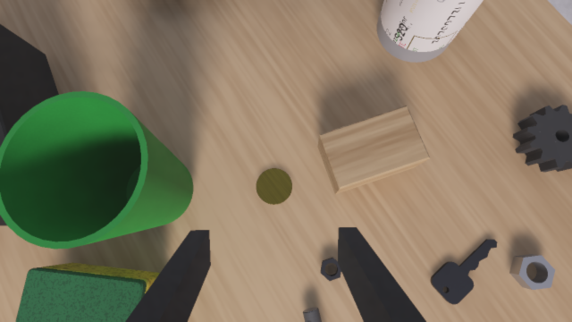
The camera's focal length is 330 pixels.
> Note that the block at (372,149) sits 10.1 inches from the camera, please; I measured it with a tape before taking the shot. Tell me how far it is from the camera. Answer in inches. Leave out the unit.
10.1
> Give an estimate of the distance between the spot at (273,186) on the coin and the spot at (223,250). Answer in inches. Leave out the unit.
2.8
